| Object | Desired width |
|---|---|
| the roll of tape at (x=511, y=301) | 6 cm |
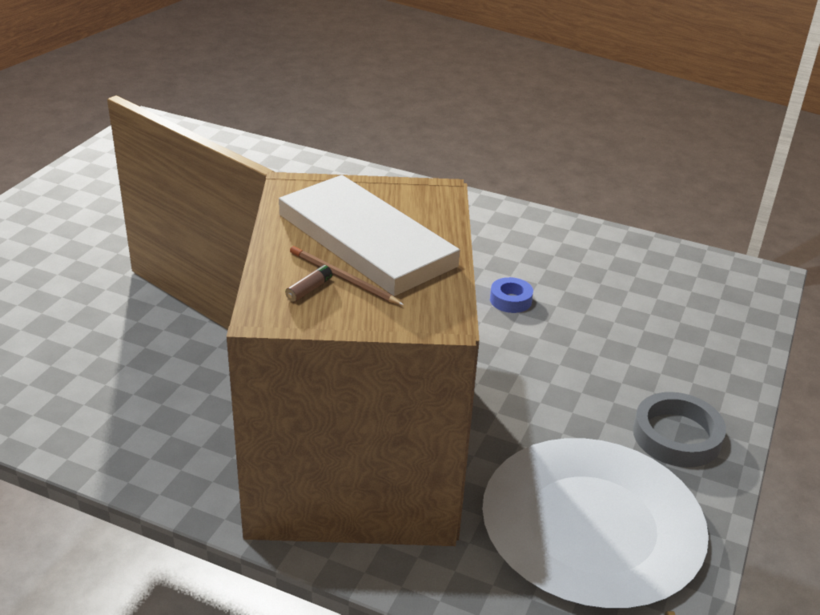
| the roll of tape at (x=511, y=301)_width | 5.6 cm |
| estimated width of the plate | 23.1 cm |
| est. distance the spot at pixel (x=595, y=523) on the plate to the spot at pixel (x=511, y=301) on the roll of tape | 37.8 cm |
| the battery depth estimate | 92.8 cm |
